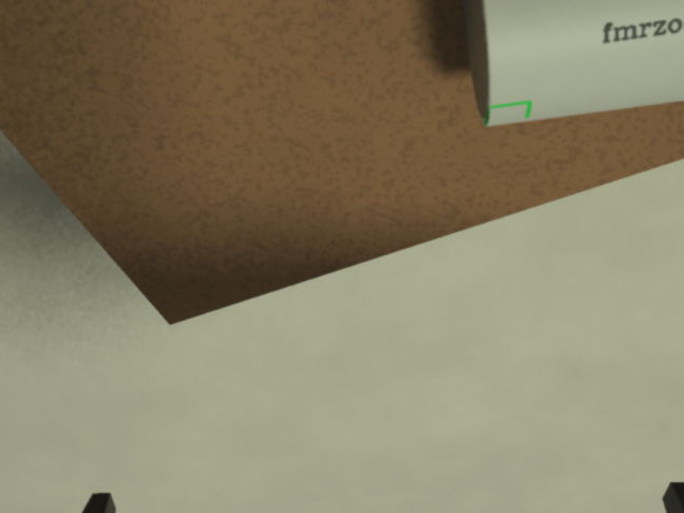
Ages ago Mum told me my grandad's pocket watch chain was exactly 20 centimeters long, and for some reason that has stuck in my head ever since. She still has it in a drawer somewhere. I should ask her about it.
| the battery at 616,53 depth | 12 centimeters |
